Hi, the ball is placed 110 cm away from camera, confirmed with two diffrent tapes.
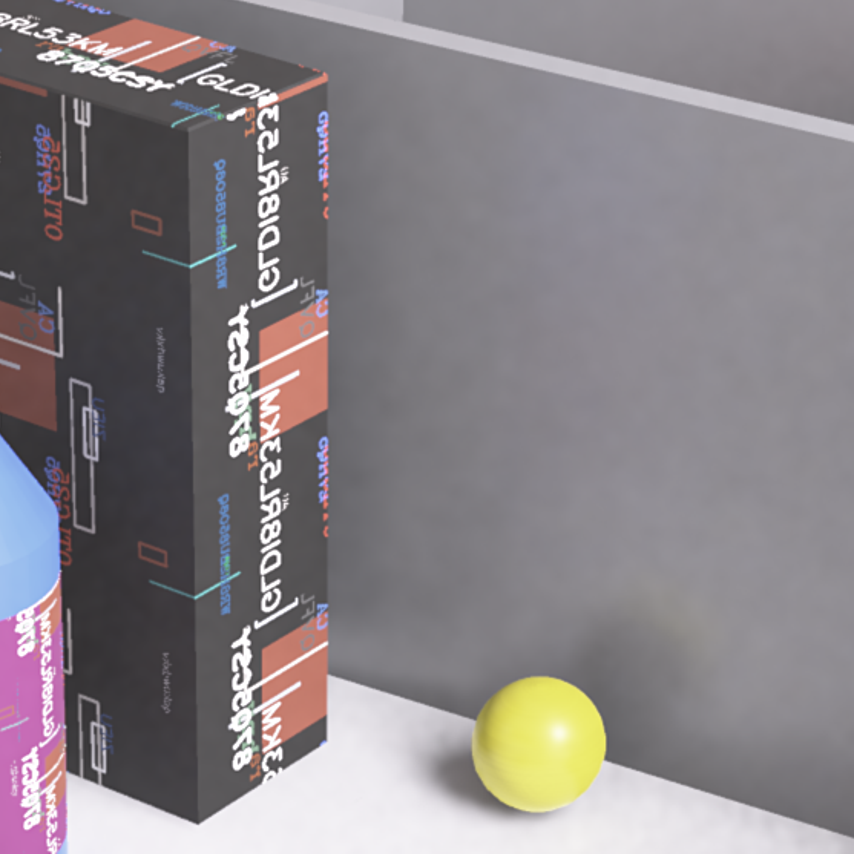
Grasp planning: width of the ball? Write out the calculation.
Distance from the camera = 110.0 cm (as stated)
Edge pixels: (491, 791), (586, 696)
Size in the image = √((586 - 491)² + (791 - 696)²) = 134 px
Focal length ≈ 3750 px
Actual size = distance from the camera × size in the image / focal length = 110.0 × 134 / 3750 = 3.9 cm
